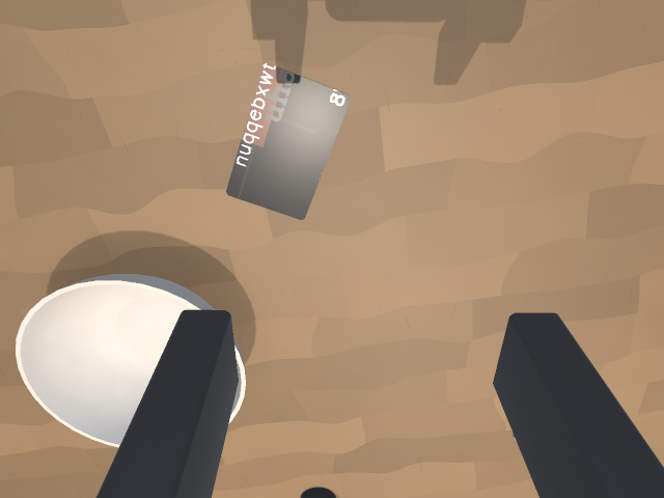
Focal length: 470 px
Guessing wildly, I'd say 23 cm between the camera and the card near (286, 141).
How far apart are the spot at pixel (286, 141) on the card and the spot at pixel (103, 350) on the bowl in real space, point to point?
21.4 cm
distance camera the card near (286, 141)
28.6 cm
